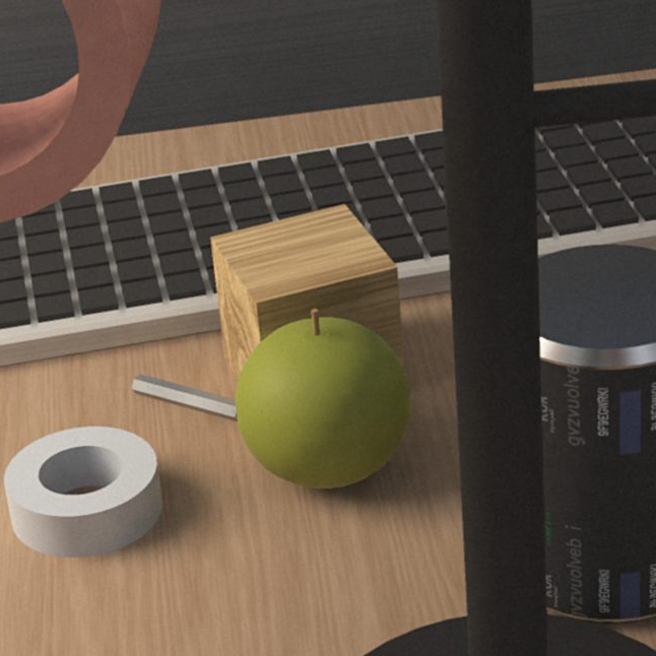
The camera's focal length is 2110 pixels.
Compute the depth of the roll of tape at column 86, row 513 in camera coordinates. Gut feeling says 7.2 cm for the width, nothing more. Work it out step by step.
Physical span ≈ 5.7 cm
Edge pixels: (8, 504), (159, 479)
Apparent span = √((159 − 8)² + (504 − 479)²) = 153 px
Depth = focal length × physical span / apparent span = 2110 × 5.7 / 153 = 78.6 cm
